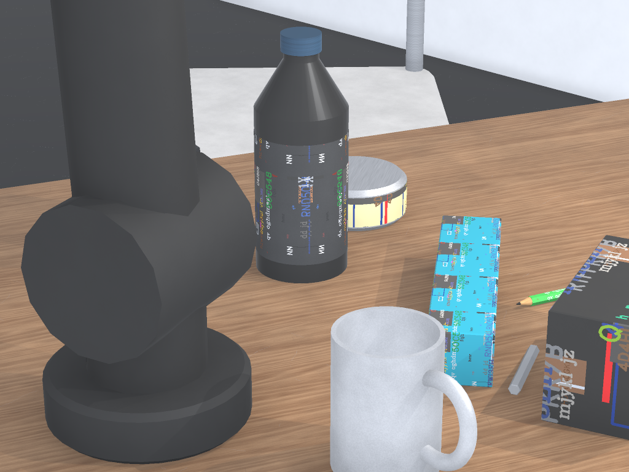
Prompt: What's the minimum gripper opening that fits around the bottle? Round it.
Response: 7 cm

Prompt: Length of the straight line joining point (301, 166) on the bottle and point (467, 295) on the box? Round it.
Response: 16 cm

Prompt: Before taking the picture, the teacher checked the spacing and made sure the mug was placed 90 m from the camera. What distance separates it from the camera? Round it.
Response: Roughly 90 cm. The 90 m figure must have the wrong number or unit.

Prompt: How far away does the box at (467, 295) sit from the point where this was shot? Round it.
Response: 107 cm

